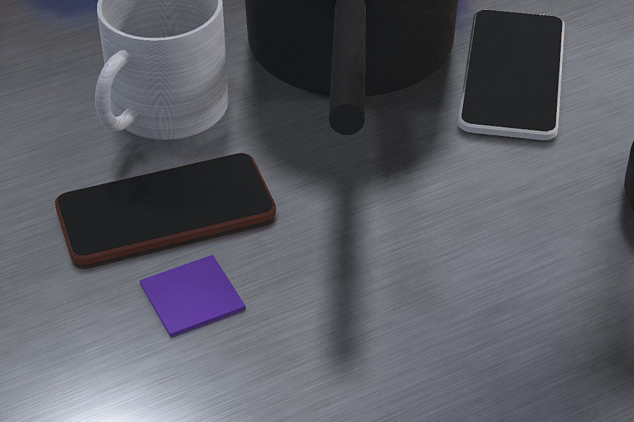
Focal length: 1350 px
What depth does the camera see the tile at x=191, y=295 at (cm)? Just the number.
86.6
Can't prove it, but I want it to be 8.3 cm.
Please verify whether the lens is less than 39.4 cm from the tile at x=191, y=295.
no
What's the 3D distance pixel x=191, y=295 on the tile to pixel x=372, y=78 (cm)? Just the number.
24.3
